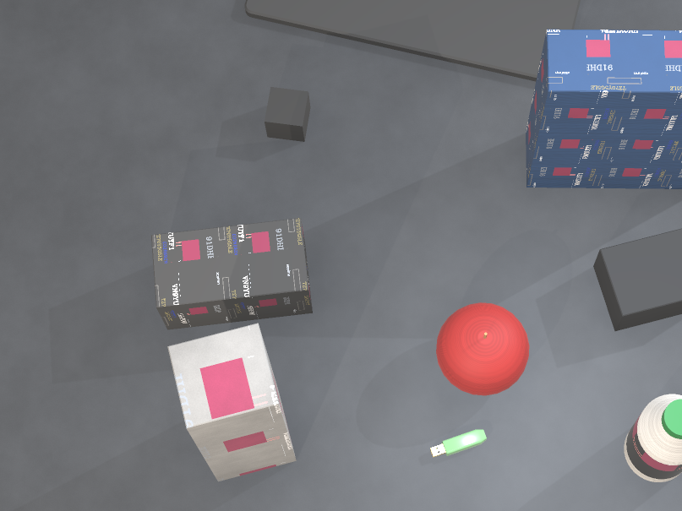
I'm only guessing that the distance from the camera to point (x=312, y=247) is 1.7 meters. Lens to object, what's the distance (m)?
1.38 meters.

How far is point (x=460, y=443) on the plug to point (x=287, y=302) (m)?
0.2 meters.

